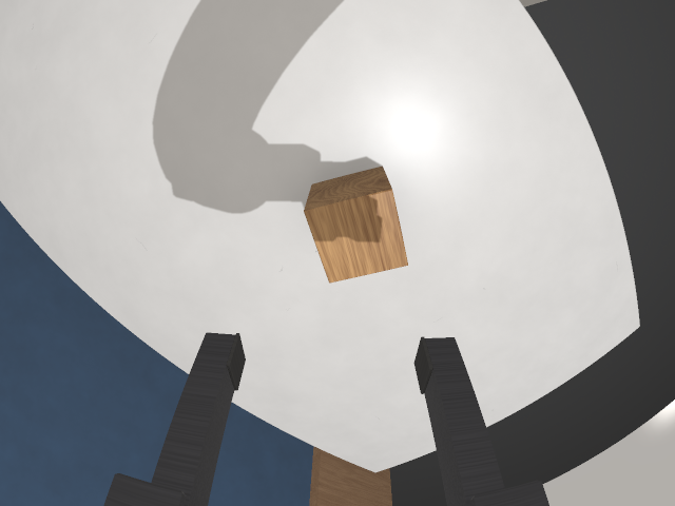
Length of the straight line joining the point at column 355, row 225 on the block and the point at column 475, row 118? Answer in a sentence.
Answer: It's about 13.1 centimetres.
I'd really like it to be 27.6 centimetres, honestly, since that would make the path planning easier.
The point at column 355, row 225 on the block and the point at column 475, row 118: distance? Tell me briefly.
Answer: Straight line: 13.1 centimetres.
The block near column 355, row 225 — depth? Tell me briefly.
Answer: 21.2 centimetres.
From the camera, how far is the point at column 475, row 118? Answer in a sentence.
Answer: It's 22.7 centimetres away.
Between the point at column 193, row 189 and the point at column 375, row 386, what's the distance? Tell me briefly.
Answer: Just about 30.6 centimetres.
